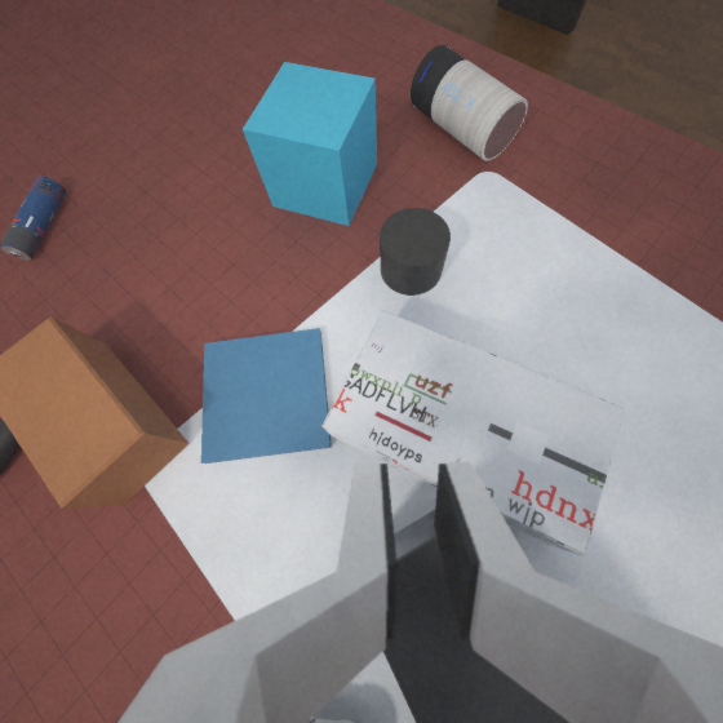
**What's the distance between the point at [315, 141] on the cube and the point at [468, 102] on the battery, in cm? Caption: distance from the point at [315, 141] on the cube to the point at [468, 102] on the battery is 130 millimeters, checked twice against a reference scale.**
13 cm.

